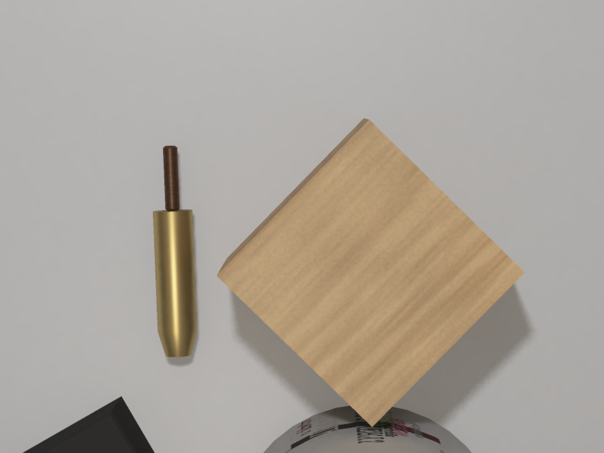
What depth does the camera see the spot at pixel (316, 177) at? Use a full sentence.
The camera sees the spot at pixel (316, 177) at a depth of 48.2 cm.
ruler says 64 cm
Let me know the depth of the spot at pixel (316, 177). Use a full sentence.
Seen from the camera, the spot at pixel (316, 177) lies at a depth of 64 cm.
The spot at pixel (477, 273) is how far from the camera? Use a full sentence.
The z-distance from the camera to the spot at pixel (477, 273) is 64.2 cm.
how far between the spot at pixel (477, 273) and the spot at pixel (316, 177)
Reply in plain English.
Straight-line distance, the spot at pixel (477, 273) to the spot at pixel (316, 177): 6.3 cm.
